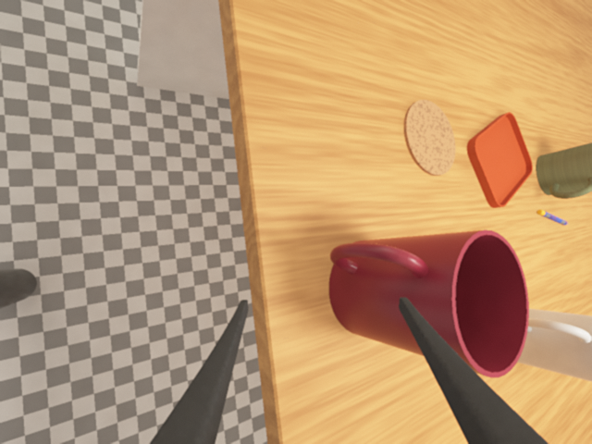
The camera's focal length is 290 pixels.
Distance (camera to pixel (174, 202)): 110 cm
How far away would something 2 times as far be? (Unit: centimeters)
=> 220 cm
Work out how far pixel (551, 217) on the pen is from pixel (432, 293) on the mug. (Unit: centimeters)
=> 51.7 cm
